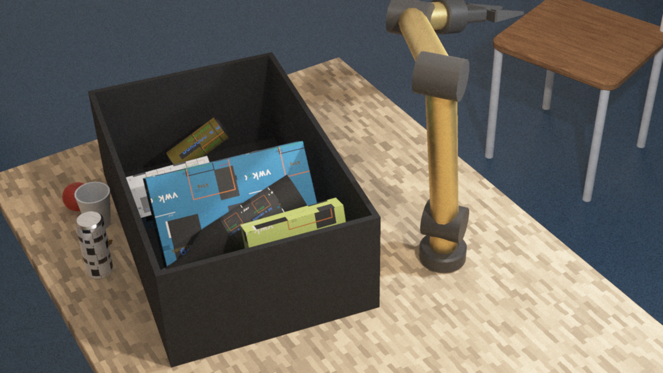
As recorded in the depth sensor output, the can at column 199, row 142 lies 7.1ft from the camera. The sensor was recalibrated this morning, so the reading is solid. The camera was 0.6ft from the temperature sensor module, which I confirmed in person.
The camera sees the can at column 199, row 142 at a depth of 7.1ft.
